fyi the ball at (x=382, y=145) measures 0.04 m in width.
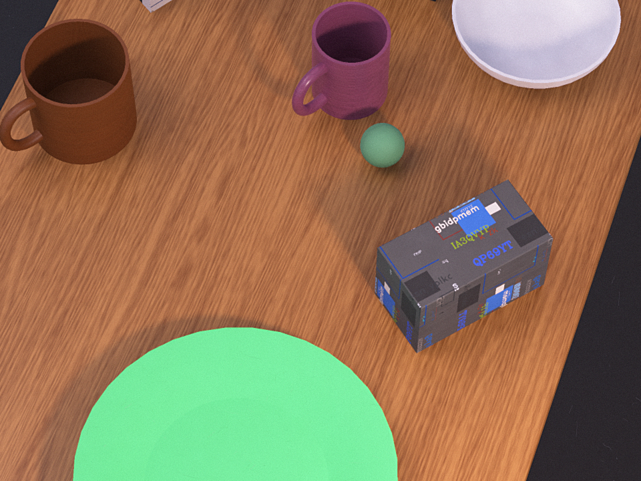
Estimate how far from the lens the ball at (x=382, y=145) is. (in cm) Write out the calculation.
Real size = 4.0 cm, as given
Opposite edges: (360, 145), (404, 145)
Apparent size = 404 - 360 = 44 px
Focal length ≈ 2040 px
Depth = focal length · real size / apparent size = 2040 · 4.0 / 44 = 185.5 cm
